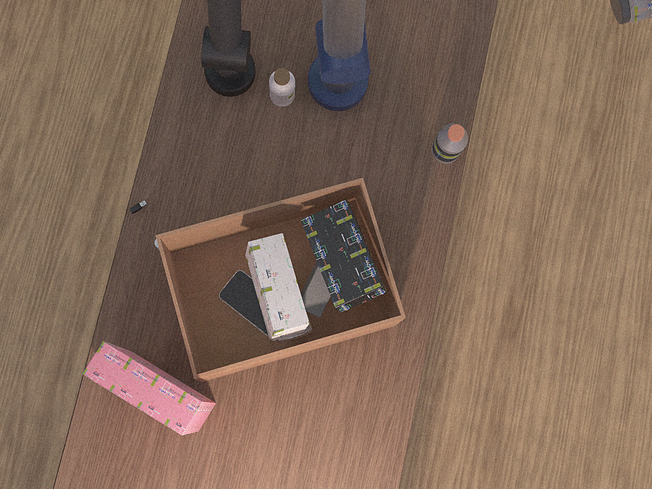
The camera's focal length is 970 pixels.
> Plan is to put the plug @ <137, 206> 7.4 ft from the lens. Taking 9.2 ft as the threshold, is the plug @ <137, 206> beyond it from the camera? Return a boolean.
false
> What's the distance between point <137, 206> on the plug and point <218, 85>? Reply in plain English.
roughly 0.9 ft
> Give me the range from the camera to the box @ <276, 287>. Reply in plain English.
Roughly 5.4 ft.
